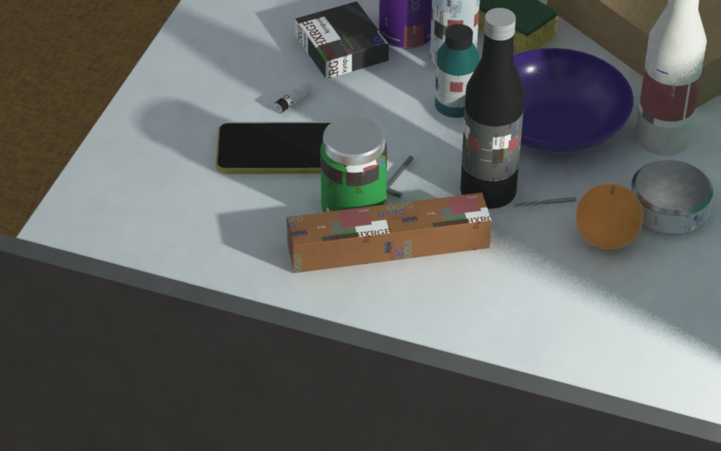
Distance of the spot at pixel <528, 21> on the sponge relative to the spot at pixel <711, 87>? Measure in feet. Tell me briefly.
Around 0.7ft.

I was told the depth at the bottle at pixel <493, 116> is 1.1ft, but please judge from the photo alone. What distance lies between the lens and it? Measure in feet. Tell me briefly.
6.3ft or so.

